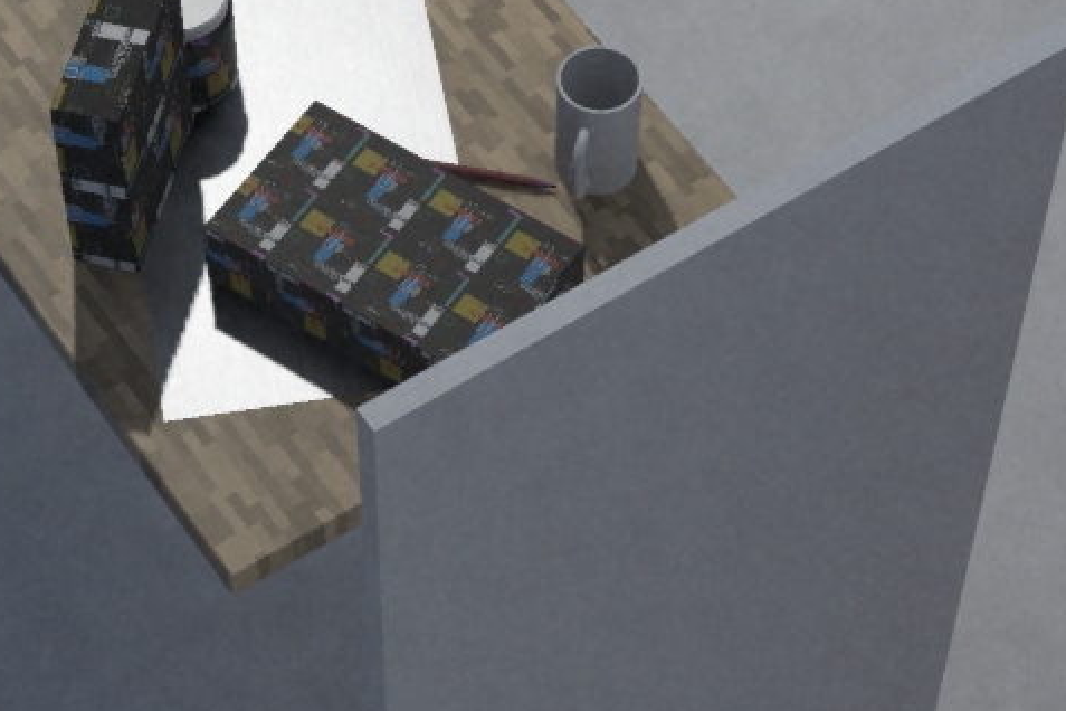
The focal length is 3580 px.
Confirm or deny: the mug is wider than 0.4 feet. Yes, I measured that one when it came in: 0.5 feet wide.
Yes.

